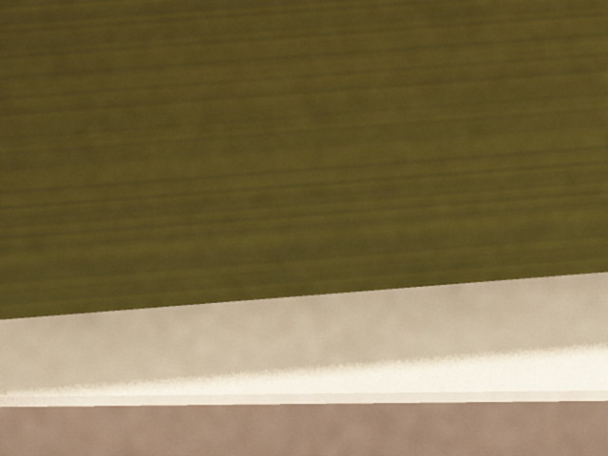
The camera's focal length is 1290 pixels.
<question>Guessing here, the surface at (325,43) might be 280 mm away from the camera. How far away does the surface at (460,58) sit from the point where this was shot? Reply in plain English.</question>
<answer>The surface at (460,58) has a depth from the camera of 381 mm.</answer>
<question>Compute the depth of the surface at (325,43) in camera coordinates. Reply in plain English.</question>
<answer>The camera is separated from the surface at (325,43) by 377 mm.</answer>
